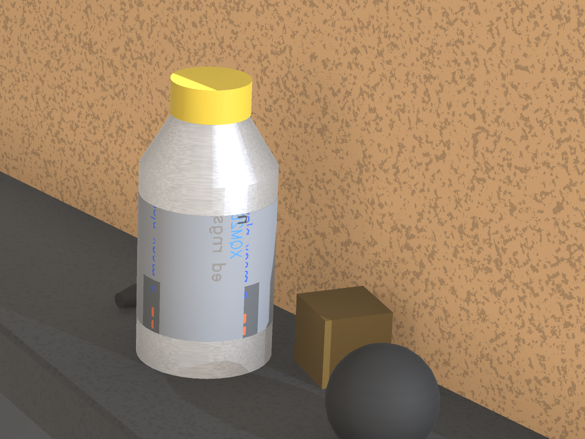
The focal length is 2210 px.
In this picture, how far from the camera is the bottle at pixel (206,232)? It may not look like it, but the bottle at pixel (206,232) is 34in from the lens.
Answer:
34in.
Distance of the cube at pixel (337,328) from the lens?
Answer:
34.4in.
